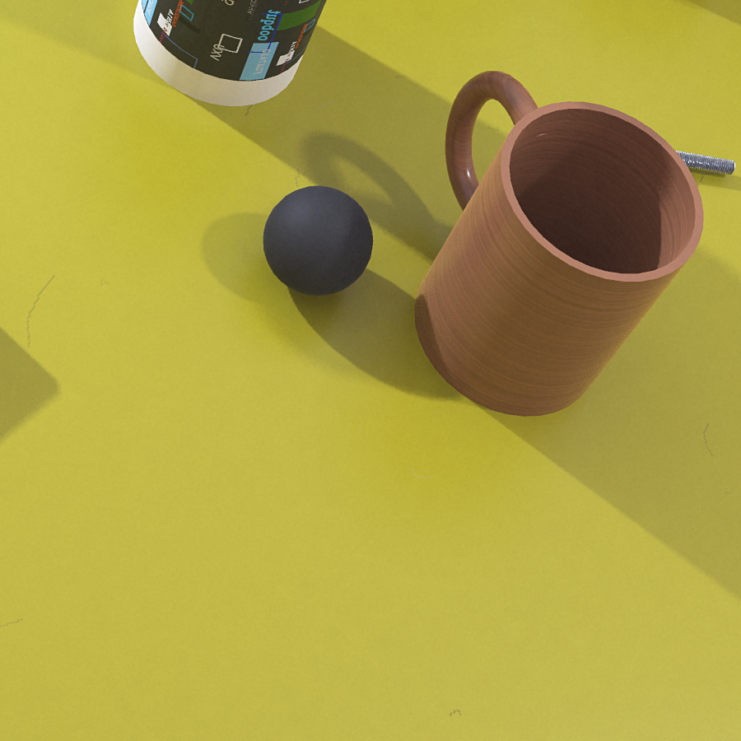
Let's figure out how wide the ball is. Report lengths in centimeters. 3.7 centimetres
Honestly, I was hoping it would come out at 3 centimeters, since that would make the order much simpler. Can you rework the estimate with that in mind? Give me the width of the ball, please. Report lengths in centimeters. 3.7 centimetres
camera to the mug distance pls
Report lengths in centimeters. 63.4 centimetres
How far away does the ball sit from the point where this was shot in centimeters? 65.7 centimetres
